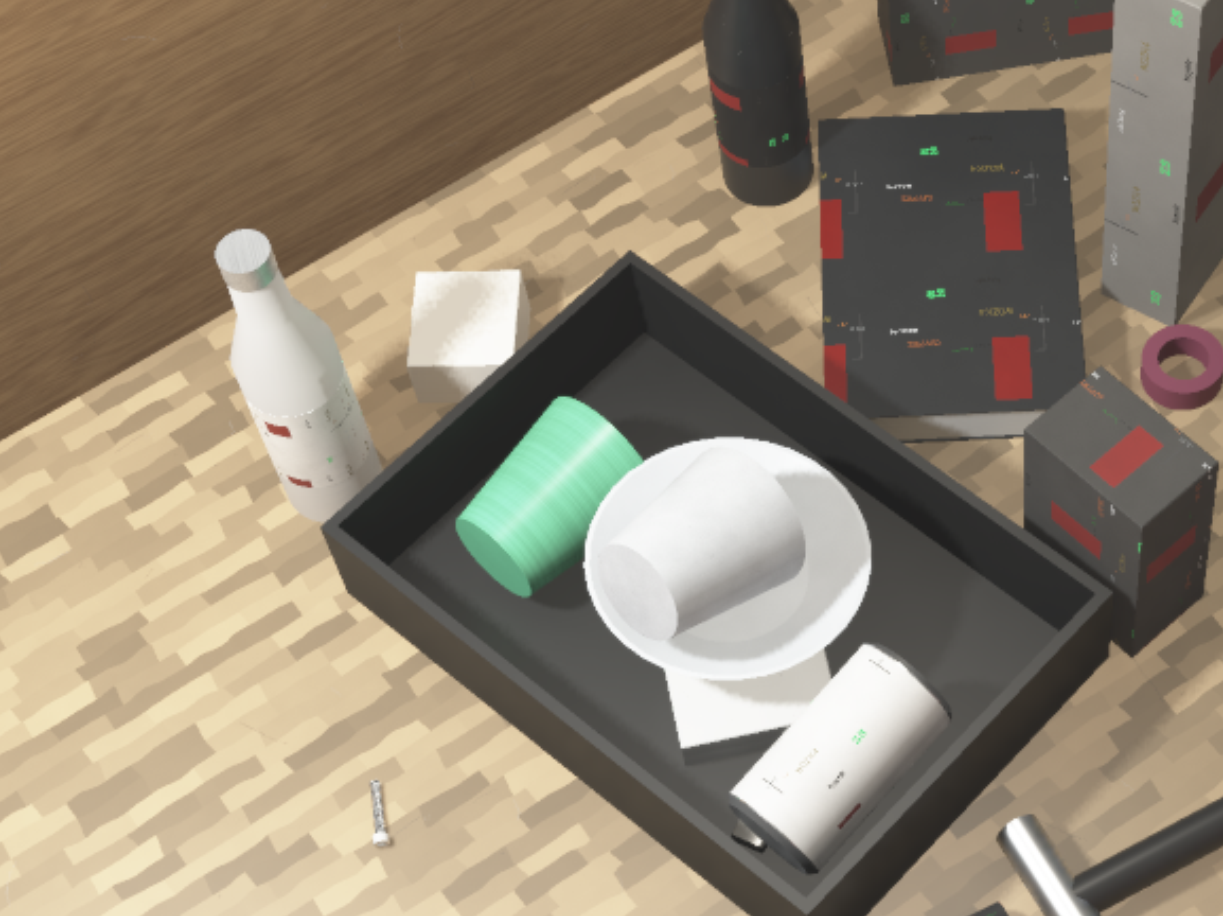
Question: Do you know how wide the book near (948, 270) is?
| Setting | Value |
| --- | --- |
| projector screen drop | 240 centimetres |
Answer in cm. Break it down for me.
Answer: Depth ≈ 171.7 cm
Edges: (824, 283), (1076, 271)
Size in pixels = √((1076 − 824)² + (283 − 271)²) = 252 px
Focal length ≈ 2740 px
Physical size = depth × size in pixels ÷ focal length = 171.7 × 252 ÷ 2740 = 15.8 cm
